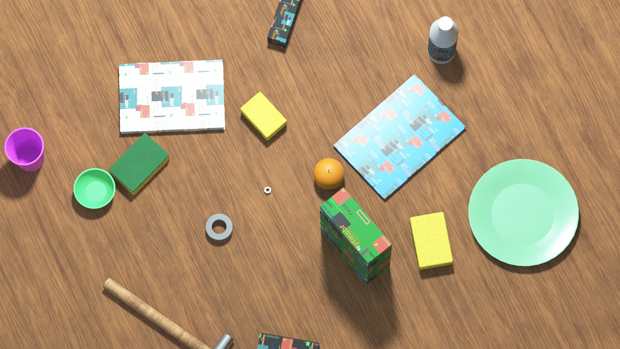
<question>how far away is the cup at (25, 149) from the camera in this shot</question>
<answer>Roughly 4.5 m.</answer>
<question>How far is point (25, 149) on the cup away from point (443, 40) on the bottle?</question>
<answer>Close to 0.9 m.</answer>
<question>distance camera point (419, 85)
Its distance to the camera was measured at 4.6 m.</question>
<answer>The stated value is 4.6 m.</answer>
